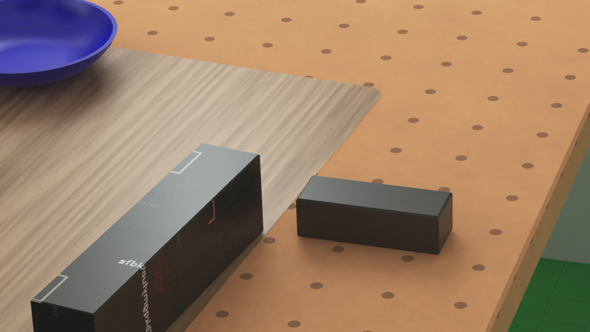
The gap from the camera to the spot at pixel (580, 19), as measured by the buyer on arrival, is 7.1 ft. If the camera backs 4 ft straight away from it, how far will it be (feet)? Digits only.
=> 11.1
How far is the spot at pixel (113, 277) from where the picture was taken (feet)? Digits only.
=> 5.5
